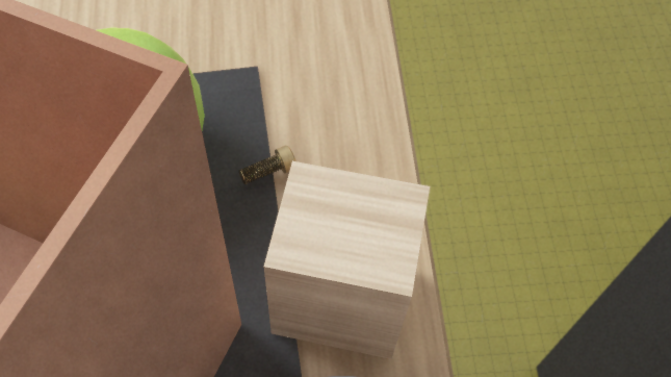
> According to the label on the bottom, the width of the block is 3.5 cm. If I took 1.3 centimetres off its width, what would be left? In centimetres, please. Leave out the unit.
2.2
